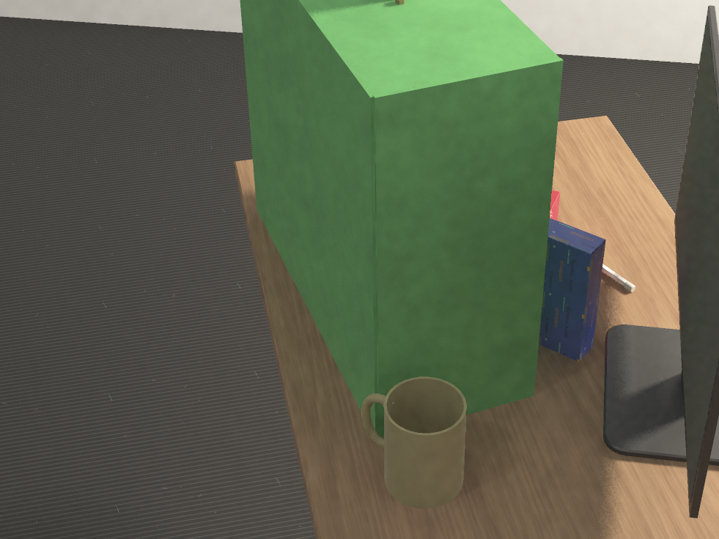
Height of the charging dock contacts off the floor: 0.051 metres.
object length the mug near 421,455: 0.14 metres
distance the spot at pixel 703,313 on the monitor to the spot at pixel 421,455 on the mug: 0.32 metres
